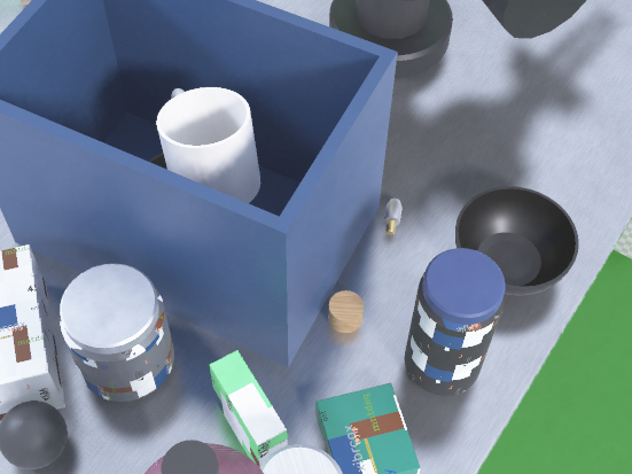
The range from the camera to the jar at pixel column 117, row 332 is 78.8cm.
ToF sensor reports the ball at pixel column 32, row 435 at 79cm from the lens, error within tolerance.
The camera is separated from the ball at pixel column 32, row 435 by 79cm.
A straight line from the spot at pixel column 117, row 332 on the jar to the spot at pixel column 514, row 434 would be 106.3cm long.
